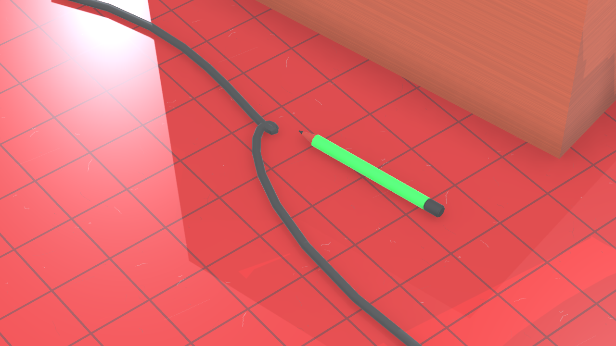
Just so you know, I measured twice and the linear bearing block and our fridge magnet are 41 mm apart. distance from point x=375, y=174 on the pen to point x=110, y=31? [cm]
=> 25.1 cm
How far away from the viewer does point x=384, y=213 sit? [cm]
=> 116.1 cm
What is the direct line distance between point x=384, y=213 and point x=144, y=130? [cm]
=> 18.7 cm
